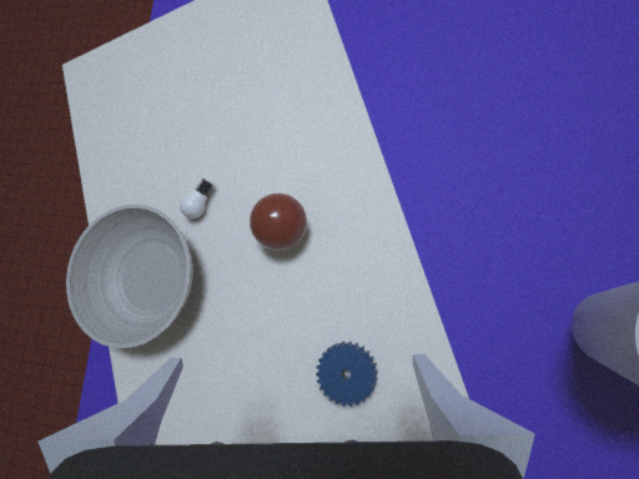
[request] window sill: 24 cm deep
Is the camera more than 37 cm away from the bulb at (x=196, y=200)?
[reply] no
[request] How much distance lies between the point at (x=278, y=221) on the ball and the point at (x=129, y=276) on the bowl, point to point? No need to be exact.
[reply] about 16 cm
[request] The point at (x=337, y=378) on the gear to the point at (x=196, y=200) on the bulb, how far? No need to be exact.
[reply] about 18 cm
